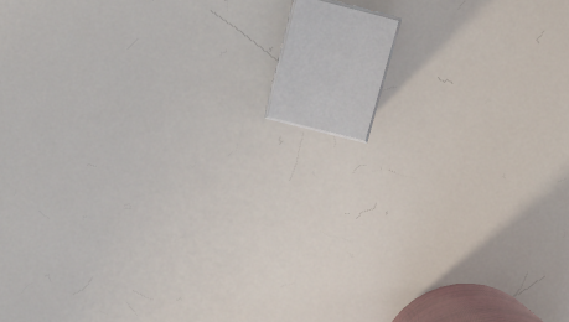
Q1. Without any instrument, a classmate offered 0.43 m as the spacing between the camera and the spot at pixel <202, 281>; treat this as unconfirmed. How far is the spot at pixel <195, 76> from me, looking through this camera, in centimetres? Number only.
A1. 24.7

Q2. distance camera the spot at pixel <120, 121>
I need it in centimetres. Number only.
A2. 24.9

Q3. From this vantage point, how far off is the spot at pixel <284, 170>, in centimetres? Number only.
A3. 25.2

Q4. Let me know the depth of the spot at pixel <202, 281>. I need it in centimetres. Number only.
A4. 26

